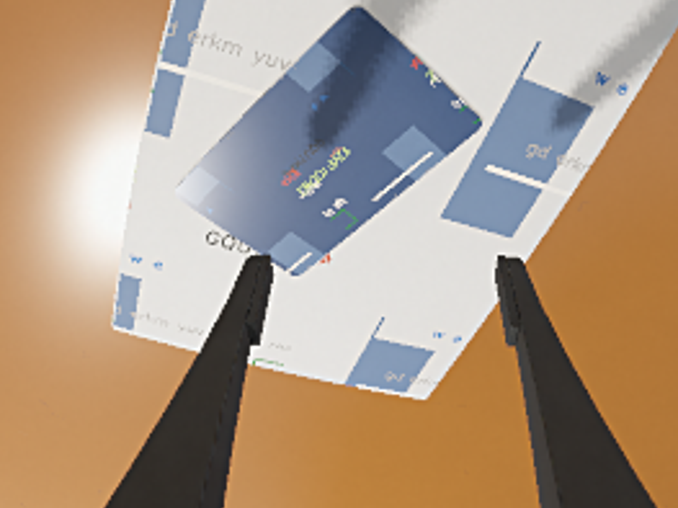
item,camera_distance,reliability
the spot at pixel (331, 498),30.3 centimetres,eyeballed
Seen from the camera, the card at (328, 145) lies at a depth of 18.6 centimetres.
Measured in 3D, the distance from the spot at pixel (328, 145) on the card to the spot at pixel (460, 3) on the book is 5.7 centimetres.
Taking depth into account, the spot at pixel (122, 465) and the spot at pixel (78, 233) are 18.8 centimetres apart.
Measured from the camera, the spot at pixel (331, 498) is 38.4 centimetres away.
